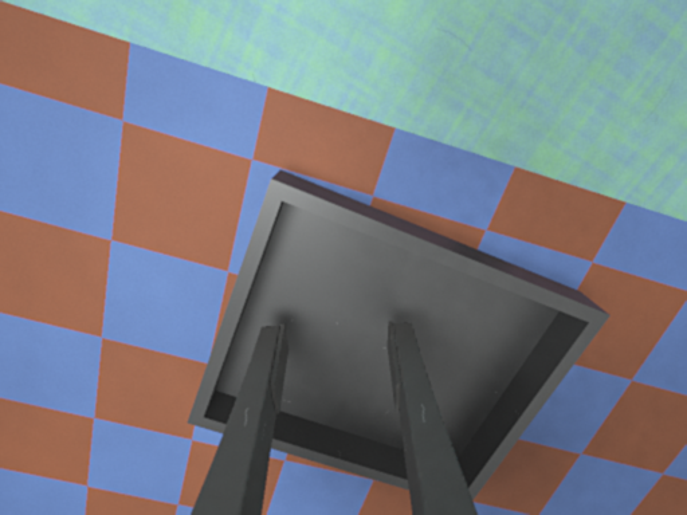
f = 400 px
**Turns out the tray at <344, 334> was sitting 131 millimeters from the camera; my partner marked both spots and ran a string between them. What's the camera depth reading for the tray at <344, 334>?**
131 millimeters.

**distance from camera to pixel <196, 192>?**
117 millimeters.

